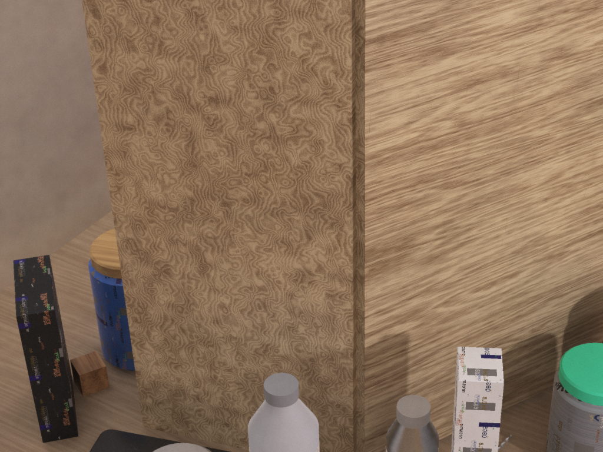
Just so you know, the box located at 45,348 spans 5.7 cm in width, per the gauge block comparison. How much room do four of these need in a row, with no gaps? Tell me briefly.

Going by the figure you gave, it's 22.8 cm.

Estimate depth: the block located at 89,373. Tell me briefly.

The depth is 162.7 cm.

